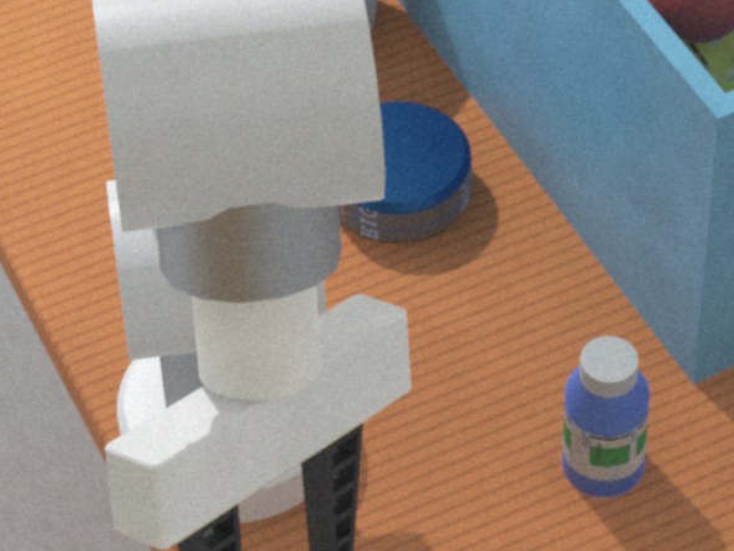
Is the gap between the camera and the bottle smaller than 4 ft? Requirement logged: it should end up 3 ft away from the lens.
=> No.
